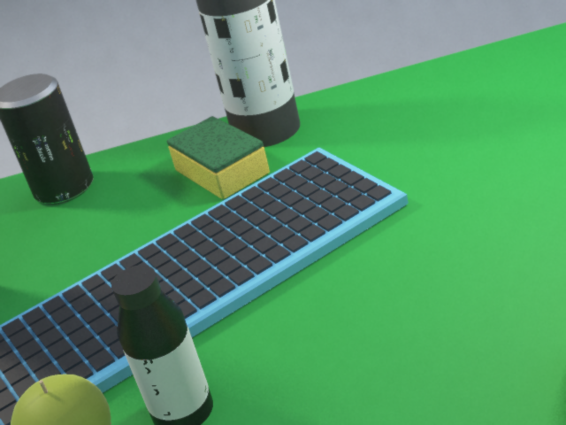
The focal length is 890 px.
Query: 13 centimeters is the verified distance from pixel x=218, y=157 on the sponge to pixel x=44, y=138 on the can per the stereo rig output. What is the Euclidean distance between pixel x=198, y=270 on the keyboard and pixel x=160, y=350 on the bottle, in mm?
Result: 129
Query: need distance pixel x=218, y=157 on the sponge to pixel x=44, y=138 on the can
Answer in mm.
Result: 130
